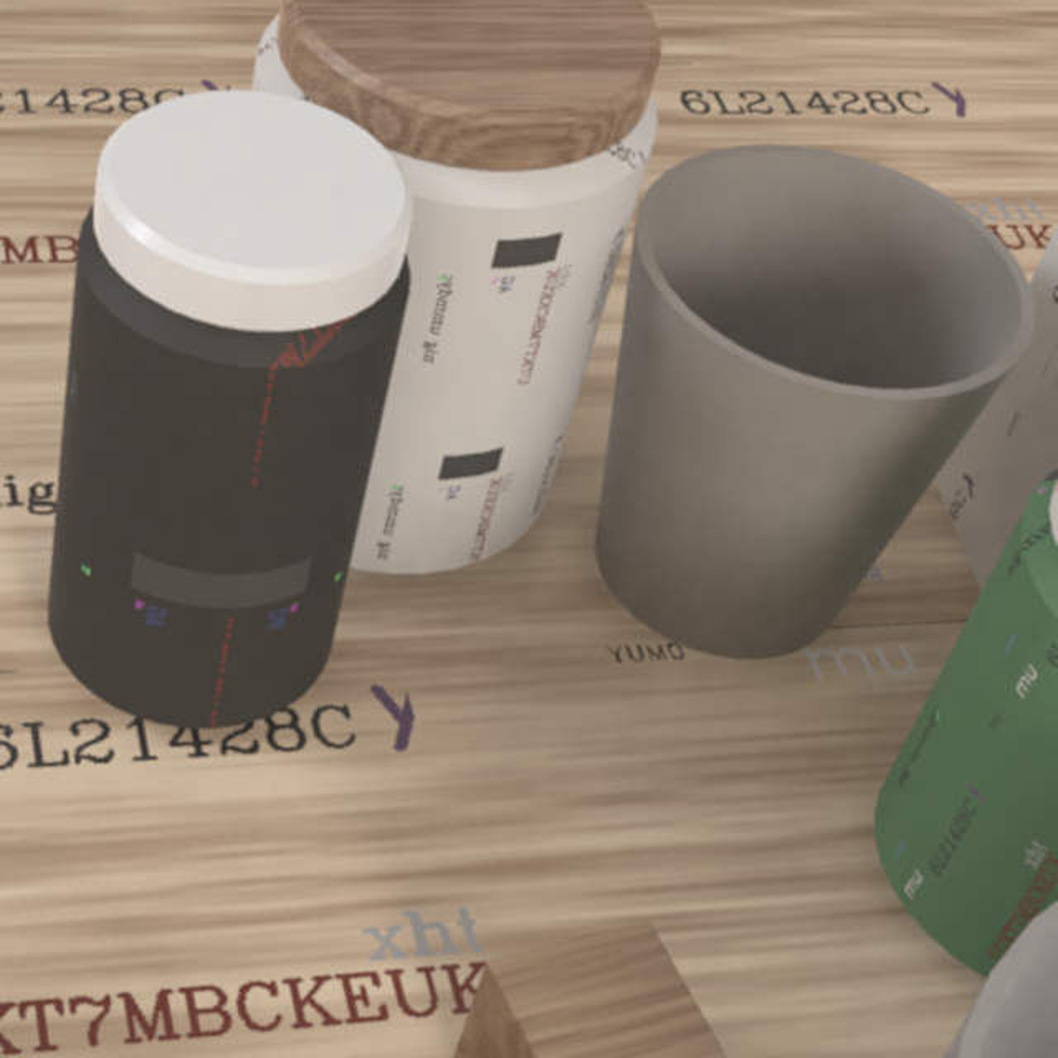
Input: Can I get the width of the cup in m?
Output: 0.081 meters.
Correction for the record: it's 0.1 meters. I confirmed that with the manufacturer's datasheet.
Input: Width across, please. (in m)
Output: 0.1 meters.
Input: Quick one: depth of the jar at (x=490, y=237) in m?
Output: 0.574 meters.
